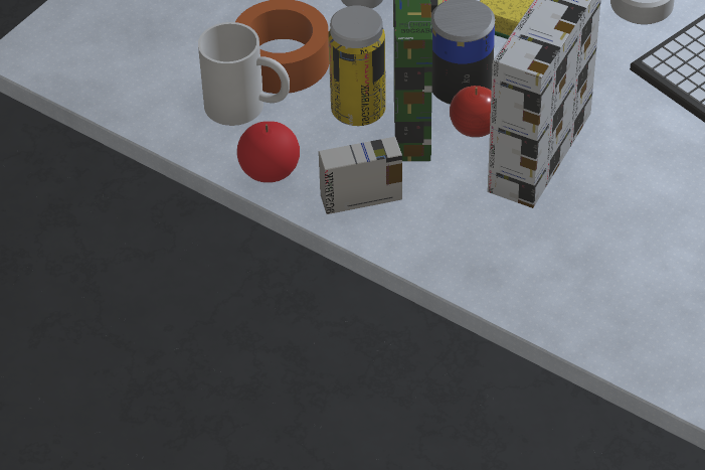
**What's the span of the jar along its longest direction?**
Around 0.14 meters, longest side.

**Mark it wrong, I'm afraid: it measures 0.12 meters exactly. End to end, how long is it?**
0.12 meters.

